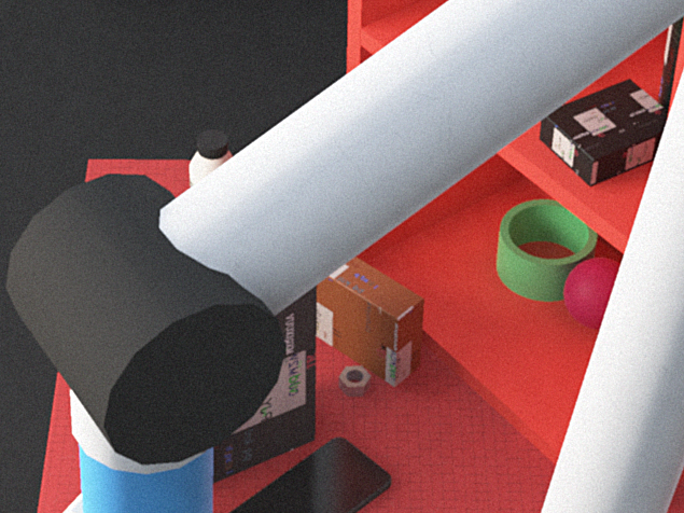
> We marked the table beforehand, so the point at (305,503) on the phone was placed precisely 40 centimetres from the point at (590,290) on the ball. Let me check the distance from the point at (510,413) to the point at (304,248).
105.6 centimetres.
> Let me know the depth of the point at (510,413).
213.1 centimetres.
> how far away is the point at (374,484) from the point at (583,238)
41.5 centimetres.
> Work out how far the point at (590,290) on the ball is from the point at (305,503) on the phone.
40 centimetres.
